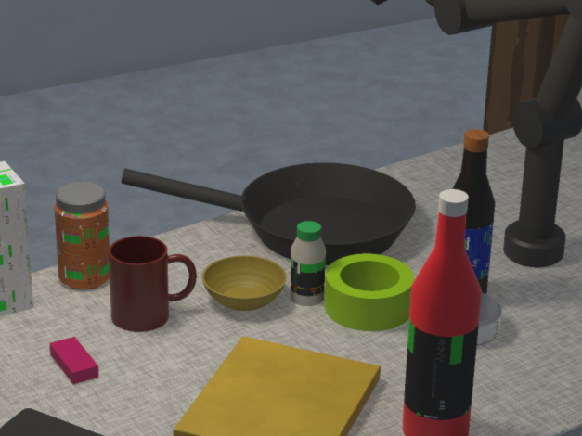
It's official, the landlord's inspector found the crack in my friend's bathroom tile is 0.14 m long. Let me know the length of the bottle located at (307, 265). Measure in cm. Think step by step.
Depth: about 211.3 cm
Opposite edges: (308, 221), (308, 305)
Size in the image = 305 - 221 = 84 px
Focal length: about 1660 px
Actual size = depth * size in the image / focal length = 211.3 * 84 / 1660 = 10.7 cm
